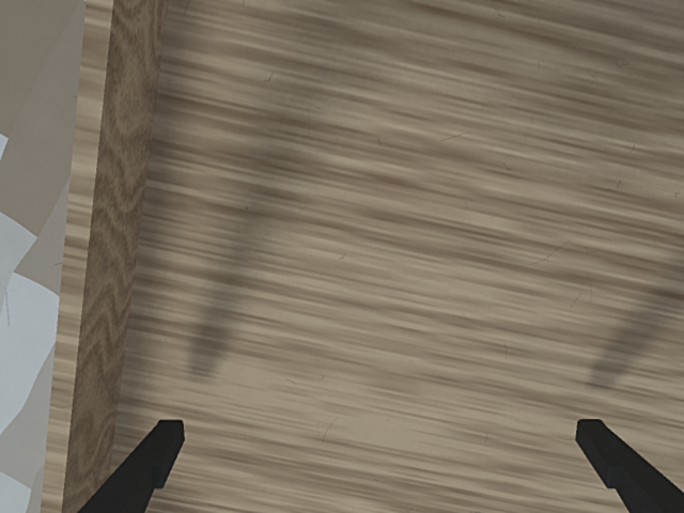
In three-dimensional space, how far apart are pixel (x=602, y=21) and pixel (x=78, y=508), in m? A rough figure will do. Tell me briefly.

About 0.18 meters.

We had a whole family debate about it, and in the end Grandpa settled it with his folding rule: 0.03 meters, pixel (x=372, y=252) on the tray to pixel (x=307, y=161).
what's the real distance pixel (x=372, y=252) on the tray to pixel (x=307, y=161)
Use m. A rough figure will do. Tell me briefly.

0.03 meters

